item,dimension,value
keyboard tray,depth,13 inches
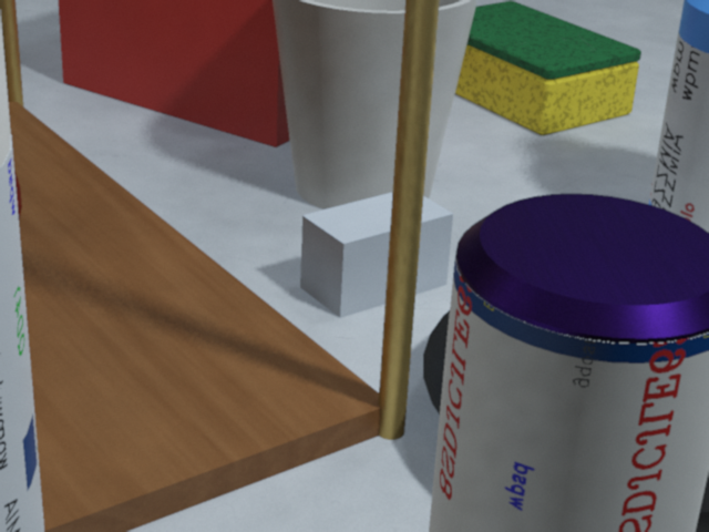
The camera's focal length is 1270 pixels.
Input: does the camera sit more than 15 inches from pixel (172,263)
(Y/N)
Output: Y
